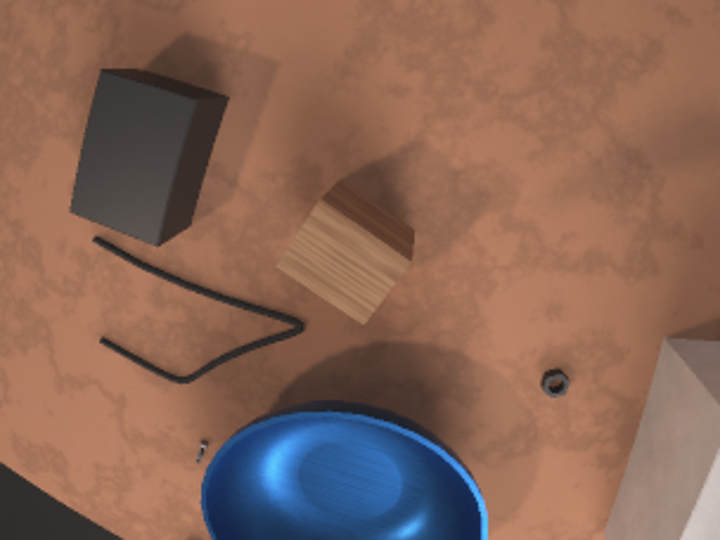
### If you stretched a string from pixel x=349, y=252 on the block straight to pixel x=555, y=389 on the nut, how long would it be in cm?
13.5

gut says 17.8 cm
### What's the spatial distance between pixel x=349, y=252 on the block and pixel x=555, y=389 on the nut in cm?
13.5

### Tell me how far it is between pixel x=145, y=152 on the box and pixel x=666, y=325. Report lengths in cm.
25.6

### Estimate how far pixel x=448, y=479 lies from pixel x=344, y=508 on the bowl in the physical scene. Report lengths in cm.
7

